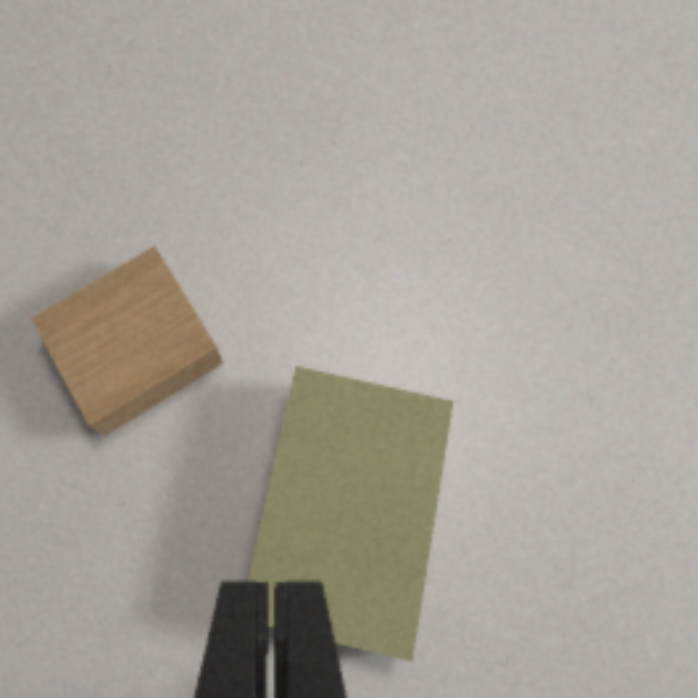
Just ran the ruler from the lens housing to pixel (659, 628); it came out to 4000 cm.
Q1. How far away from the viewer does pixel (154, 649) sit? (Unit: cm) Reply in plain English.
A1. It's 28 cm away.

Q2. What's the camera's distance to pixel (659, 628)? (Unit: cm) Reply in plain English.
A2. I think there's been a mix-up: it looks like 29 cm, not 4000 cm.

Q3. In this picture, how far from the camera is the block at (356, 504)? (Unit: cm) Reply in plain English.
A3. I'd say 26.2 cm.

